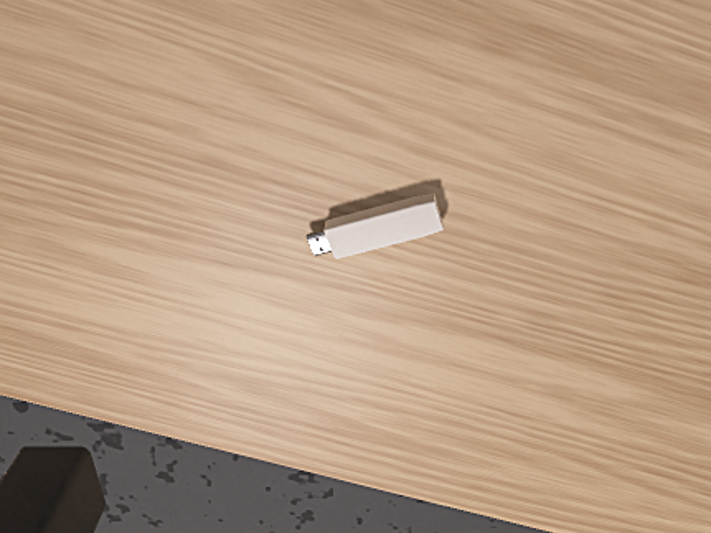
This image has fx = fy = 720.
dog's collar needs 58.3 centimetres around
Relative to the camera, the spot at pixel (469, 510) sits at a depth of 30 centimetres.
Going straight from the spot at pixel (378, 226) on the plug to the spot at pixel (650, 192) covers 8.6 centimetres.
